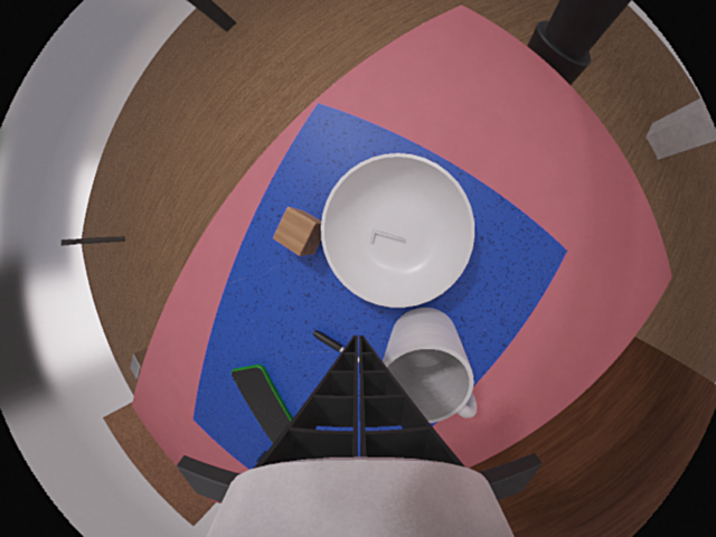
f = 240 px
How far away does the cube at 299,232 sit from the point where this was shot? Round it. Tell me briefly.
Relative to the camera, the cube at 299,232 sits at a depth of 22cm.

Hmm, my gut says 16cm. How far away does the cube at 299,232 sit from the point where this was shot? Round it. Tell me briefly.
The camera sees the cube at 299,232 at a depth of 22cm.

